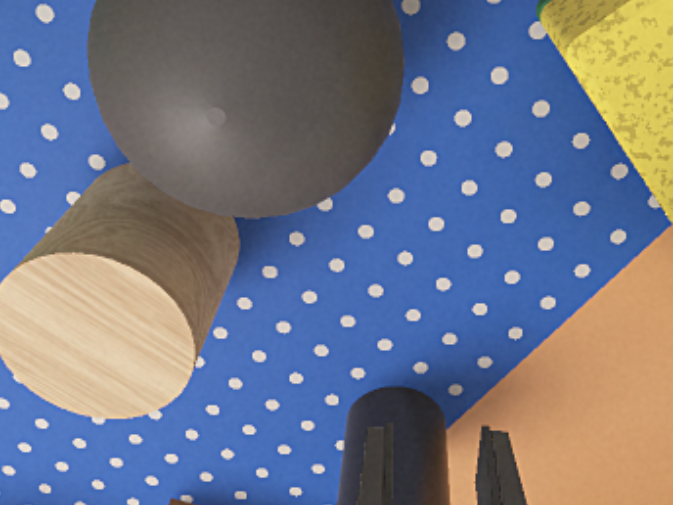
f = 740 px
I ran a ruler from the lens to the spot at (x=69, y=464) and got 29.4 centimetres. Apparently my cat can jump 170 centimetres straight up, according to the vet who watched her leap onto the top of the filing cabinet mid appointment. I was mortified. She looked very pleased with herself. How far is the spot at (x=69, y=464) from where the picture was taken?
29.4 centimetres.
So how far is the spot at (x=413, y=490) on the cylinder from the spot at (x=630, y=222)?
10.4 centimetres.
